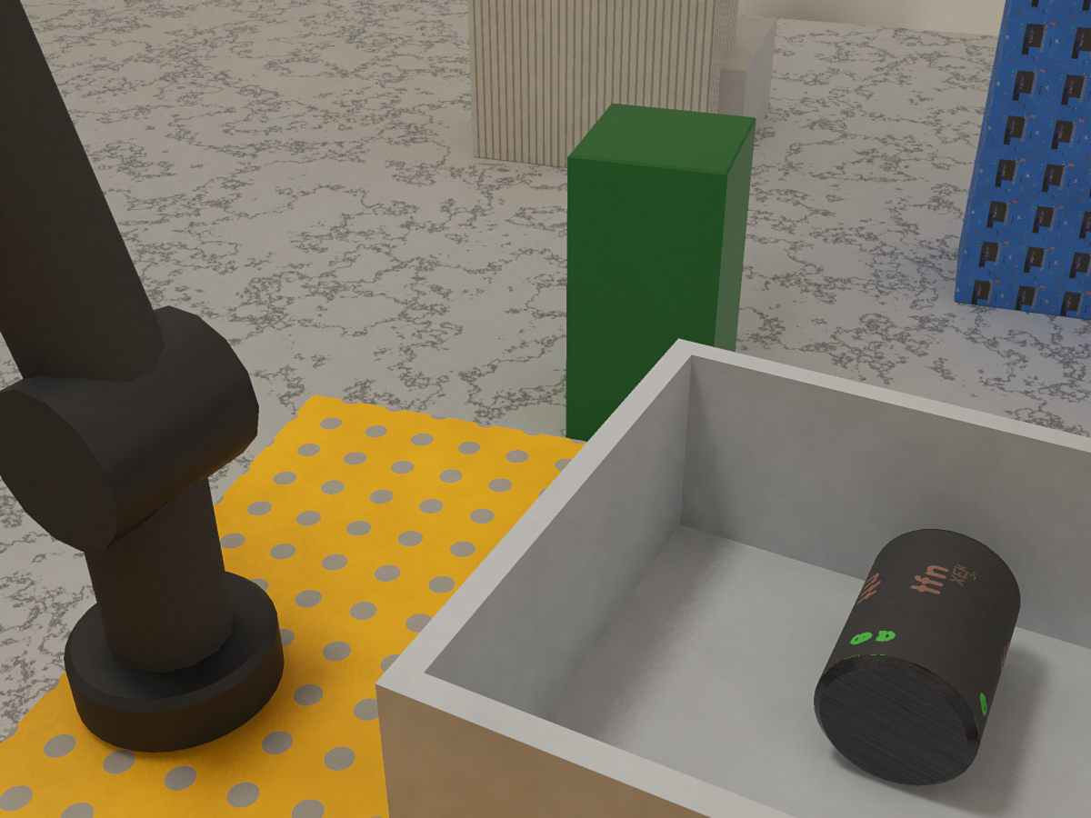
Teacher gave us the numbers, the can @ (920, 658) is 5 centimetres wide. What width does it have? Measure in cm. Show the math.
Real size = 5.0 cm (as stated)
Answer: 5.0 cm
